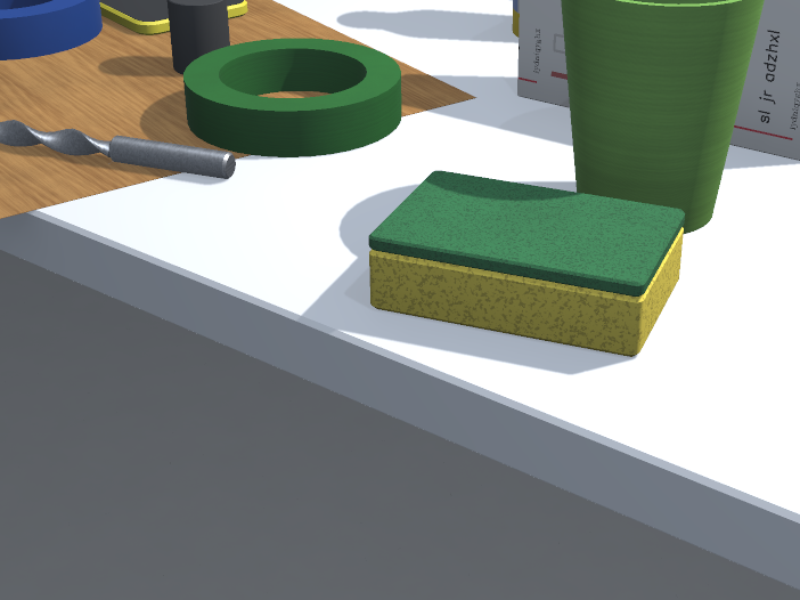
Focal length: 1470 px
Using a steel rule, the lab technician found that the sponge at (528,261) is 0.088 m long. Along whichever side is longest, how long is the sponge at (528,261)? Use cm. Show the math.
Physical size ≈ 8.8 cm (as stated)
There's nothing to calculate: the length is 8.8 cm.
